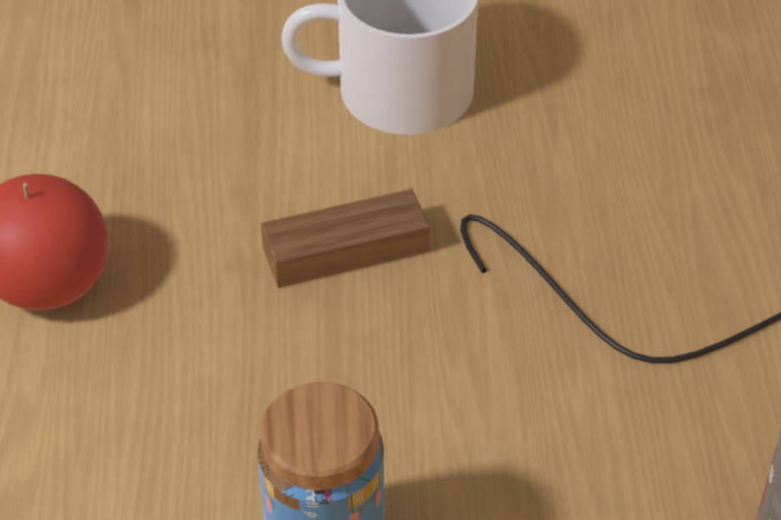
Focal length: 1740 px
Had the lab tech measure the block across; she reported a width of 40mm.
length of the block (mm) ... 99
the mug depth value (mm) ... 1084
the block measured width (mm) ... 40
